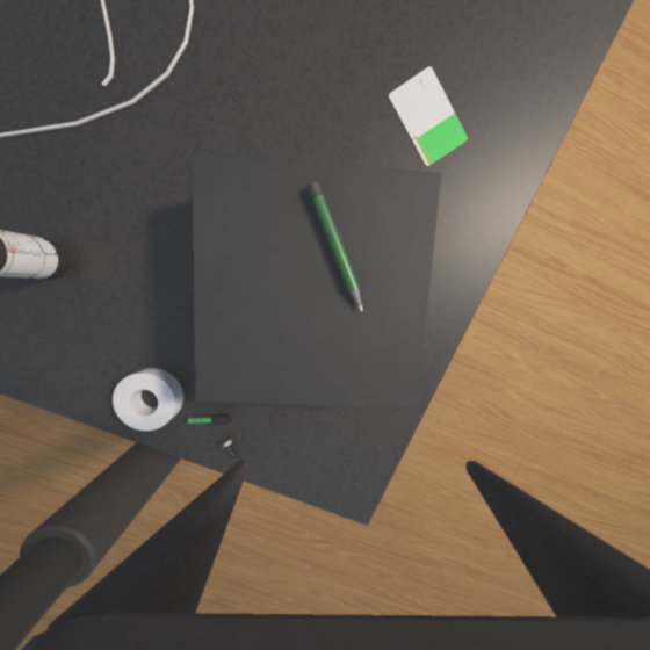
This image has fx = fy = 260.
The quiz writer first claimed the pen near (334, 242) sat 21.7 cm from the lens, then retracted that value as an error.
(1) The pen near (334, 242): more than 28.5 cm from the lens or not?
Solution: no
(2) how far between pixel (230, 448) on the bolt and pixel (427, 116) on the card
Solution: about 45 cm
